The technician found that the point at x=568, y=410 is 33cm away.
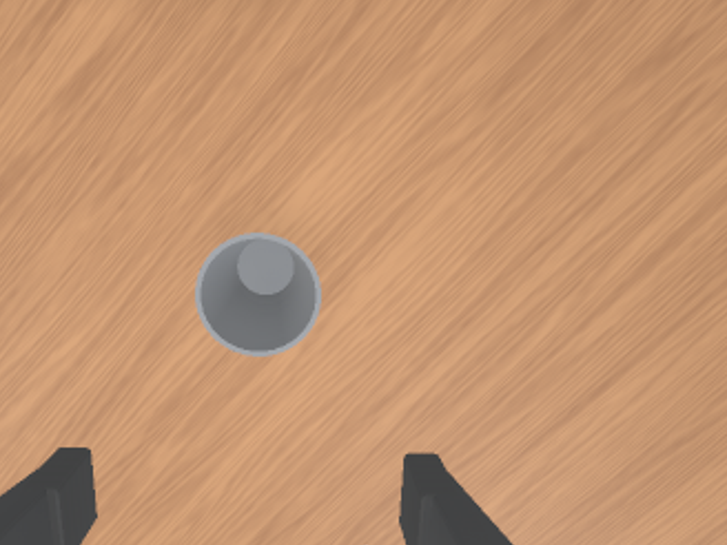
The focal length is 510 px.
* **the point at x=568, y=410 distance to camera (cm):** 33
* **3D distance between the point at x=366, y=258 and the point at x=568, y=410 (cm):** 16
